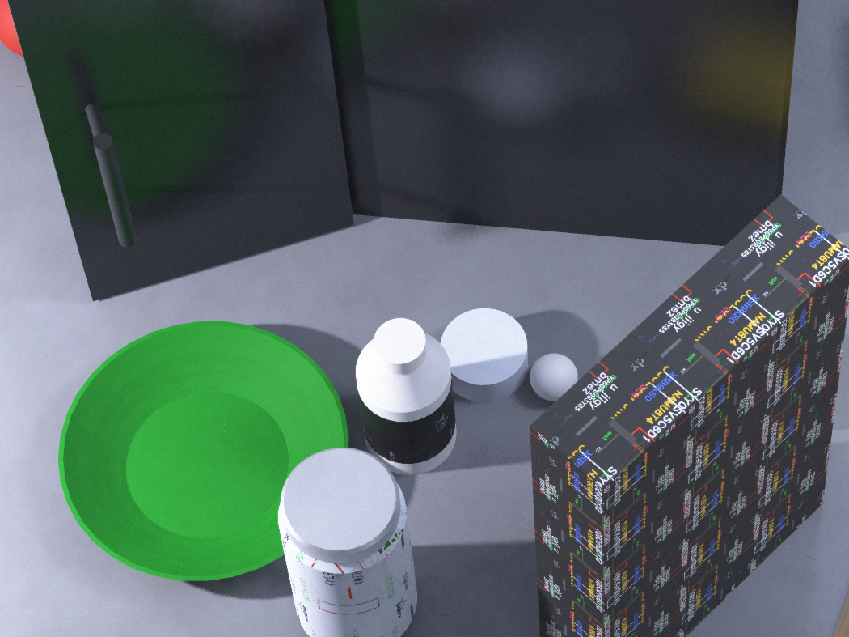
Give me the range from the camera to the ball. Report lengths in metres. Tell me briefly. Around 1.99 m.
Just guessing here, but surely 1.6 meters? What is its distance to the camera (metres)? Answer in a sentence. Its depth is about 1.99 m.
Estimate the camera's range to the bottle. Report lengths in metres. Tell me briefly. Maybe 1.91 m.
